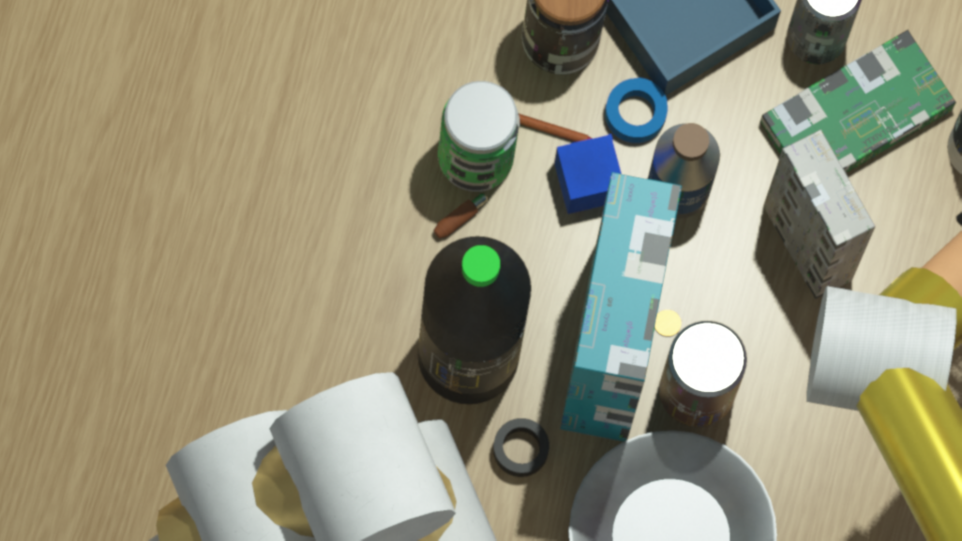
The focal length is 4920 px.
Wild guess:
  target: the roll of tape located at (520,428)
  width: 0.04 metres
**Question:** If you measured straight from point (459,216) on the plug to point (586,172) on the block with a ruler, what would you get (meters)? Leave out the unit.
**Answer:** 0.12

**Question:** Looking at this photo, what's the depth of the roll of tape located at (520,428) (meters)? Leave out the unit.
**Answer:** 4.21

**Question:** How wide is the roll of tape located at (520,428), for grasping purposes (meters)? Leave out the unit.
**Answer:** 0.05

